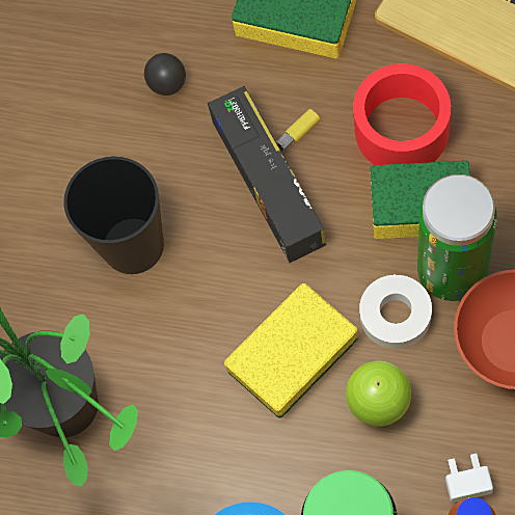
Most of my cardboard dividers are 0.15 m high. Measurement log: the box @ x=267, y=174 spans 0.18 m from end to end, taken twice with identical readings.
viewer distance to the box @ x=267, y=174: 1.31 m.
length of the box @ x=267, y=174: 0.18 m.
